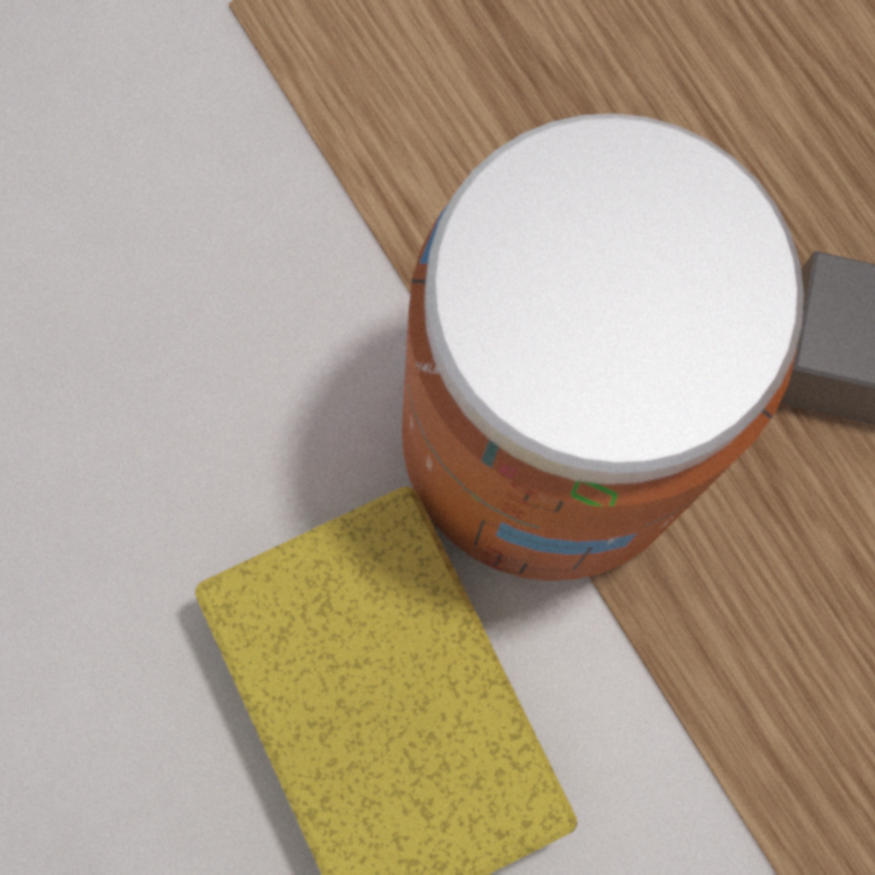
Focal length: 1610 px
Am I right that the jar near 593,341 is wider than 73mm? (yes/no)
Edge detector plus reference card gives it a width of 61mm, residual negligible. No
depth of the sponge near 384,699 319mm
